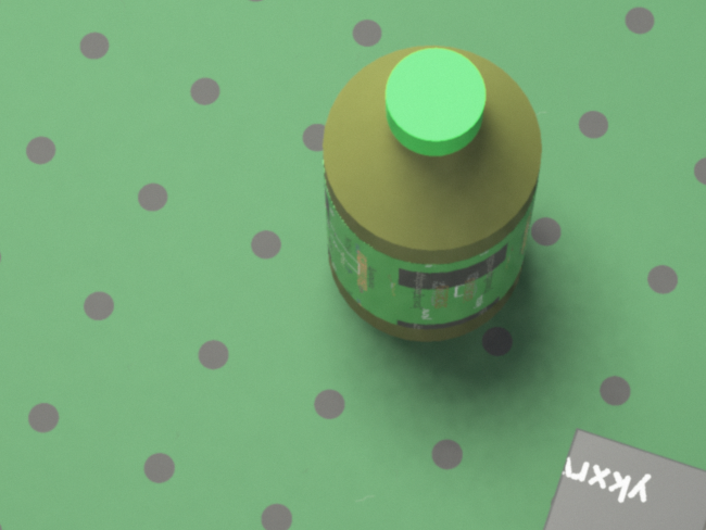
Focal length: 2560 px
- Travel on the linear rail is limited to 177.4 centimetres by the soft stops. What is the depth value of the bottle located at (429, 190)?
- 79.3 centimetres.
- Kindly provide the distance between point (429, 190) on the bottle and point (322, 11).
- 16.7 centimetres.
